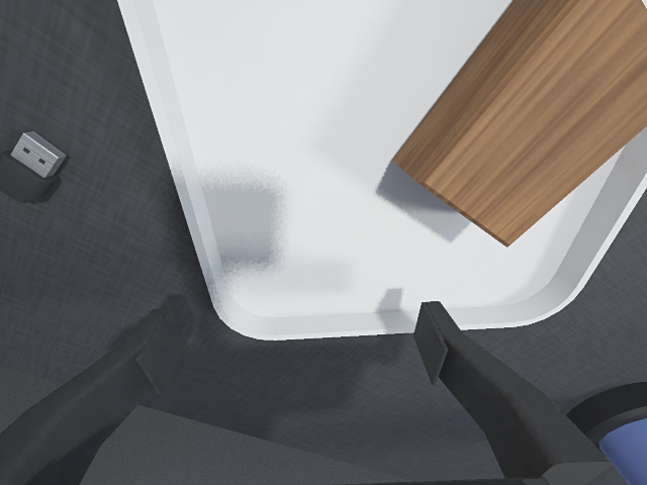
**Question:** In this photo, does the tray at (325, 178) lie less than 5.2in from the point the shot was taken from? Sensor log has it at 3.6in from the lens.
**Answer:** Yes.

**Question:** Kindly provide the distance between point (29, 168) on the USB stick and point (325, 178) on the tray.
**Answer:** ~3.6in.

